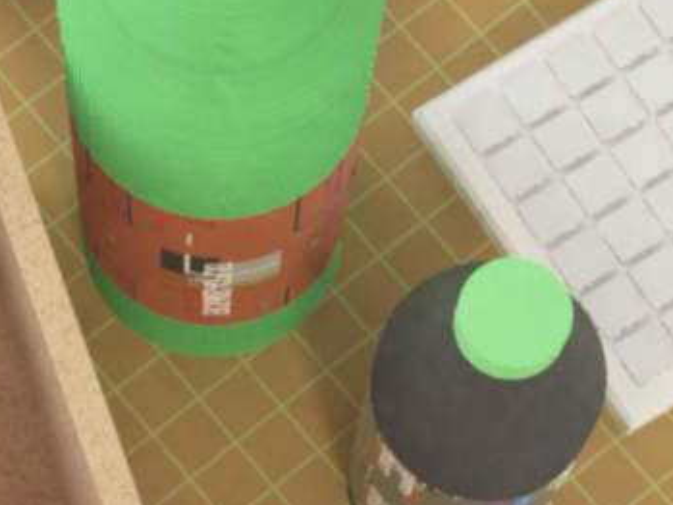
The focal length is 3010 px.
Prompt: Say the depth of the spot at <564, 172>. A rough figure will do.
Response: Around 102 centimetres.

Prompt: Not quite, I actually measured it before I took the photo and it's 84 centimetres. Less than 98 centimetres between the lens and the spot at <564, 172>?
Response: Yes.

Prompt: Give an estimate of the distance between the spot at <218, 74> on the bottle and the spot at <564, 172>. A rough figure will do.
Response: Around 22 centimetres.

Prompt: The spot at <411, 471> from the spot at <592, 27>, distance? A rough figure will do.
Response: Around 19 centimetres.

